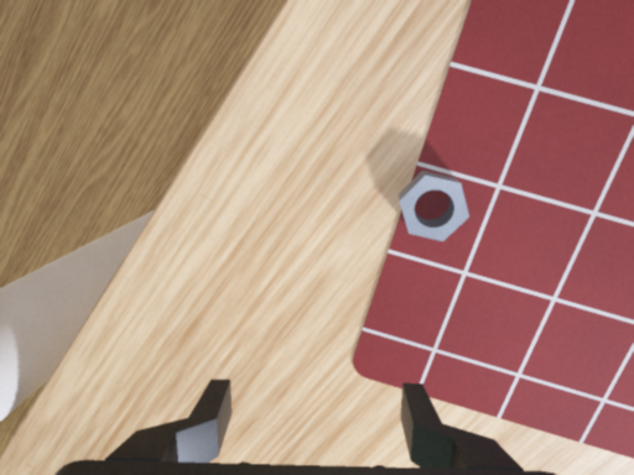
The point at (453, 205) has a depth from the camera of 24 cm.
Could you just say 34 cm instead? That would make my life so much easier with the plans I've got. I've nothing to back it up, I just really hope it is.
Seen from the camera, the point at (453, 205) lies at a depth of 24 cm.
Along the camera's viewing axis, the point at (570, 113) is 24 cm out.
